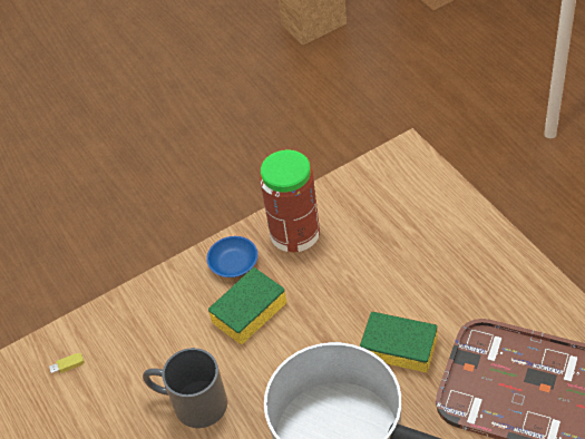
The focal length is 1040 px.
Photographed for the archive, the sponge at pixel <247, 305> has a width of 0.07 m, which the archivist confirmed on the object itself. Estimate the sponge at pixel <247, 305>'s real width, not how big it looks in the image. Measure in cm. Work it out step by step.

Physical span = 7.0 cm (from the question)
So the width is 7.0 cm.
